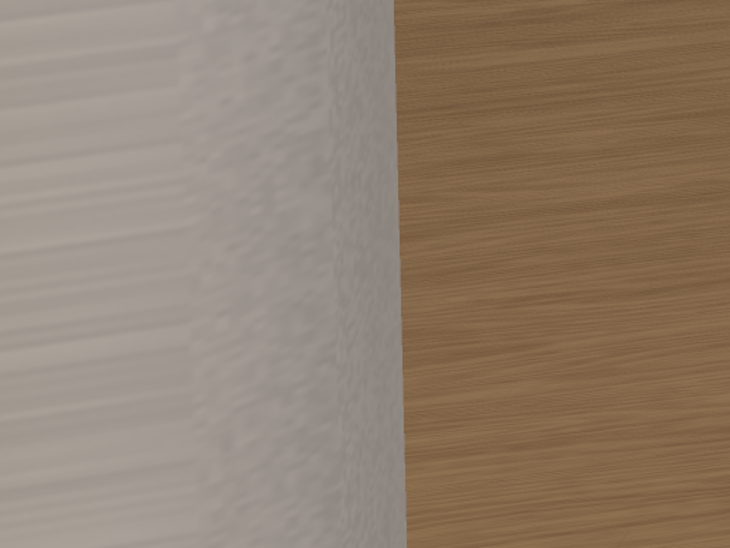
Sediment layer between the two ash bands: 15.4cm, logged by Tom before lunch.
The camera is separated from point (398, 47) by 422.7cm.
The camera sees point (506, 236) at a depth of 376.3cm.
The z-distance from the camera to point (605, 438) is 336.7cm.
